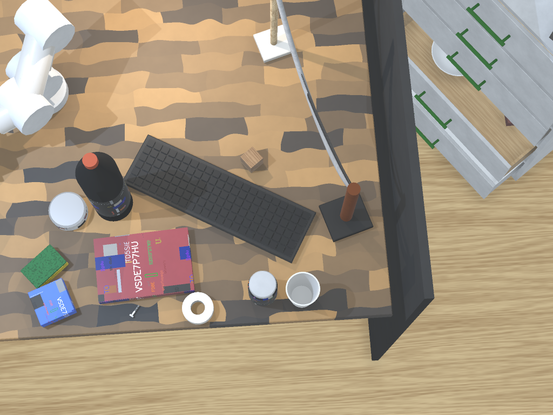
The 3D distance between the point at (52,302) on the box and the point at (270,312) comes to 0.48 meters.
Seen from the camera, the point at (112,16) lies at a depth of 2.36 meters.
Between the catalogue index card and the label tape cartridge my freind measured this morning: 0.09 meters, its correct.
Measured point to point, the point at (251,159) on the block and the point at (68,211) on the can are 0.43 meters apart.
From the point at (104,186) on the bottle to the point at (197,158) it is 0.32 meters.
